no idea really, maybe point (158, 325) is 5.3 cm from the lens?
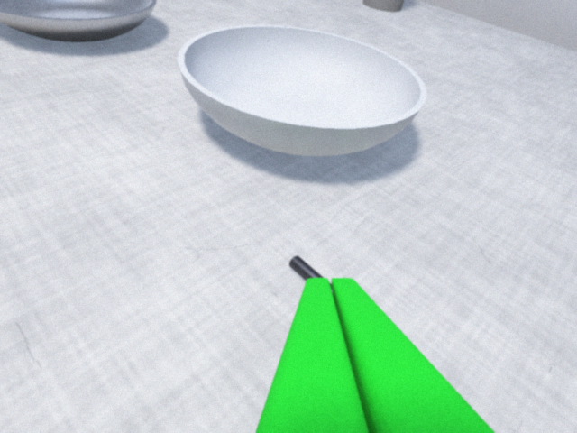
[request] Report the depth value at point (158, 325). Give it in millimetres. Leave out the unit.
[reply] 115
